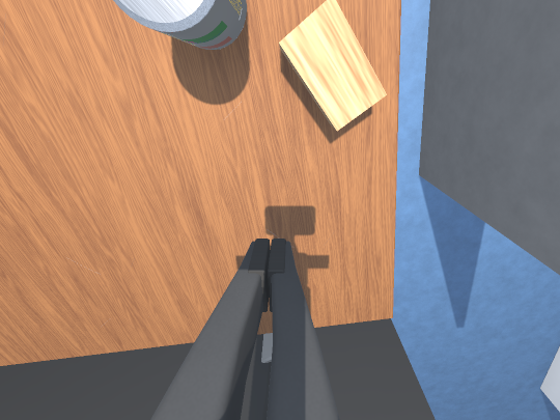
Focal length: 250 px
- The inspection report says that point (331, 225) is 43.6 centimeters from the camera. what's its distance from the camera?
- 43.6 centimeters.
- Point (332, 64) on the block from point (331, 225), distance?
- ~25.2 centimeters.
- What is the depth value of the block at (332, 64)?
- ~27.3 centimeters.
